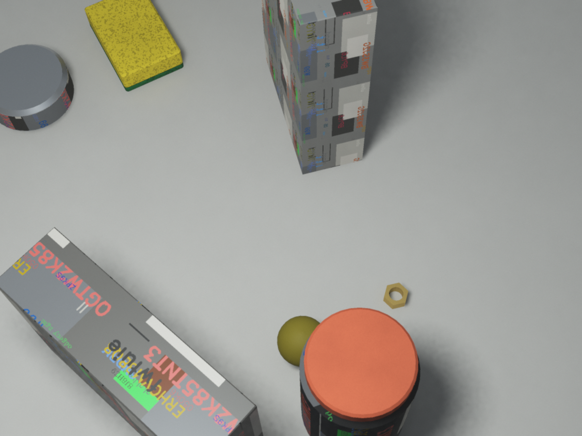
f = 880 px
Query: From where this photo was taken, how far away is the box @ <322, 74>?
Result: about 700 millimetres
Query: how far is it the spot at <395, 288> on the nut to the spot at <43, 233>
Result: about 328 millimetres
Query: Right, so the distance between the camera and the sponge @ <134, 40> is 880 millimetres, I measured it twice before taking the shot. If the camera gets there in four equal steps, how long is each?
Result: 220 millimetres
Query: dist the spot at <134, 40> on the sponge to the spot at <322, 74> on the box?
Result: about 262 millimetres
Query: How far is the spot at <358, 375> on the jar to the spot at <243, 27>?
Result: about 447 millimetres
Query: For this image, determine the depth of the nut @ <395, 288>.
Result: about 780 millimetres
